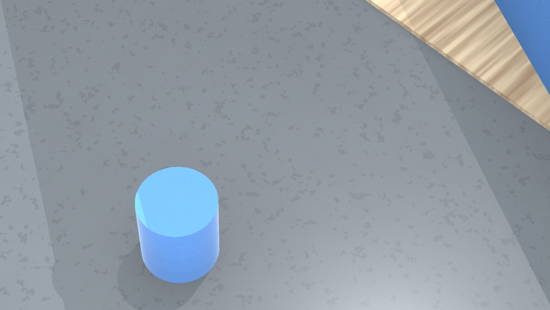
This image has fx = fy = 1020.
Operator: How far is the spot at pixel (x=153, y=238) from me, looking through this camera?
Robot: 29.3 centimetres
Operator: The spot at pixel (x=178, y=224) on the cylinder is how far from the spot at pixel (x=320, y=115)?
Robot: 8.1 centimetres
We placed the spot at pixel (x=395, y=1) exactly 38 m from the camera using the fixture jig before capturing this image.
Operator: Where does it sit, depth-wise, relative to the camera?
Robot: It looks closer to 38.1 centimetres, so I'd double-check that 38 m.
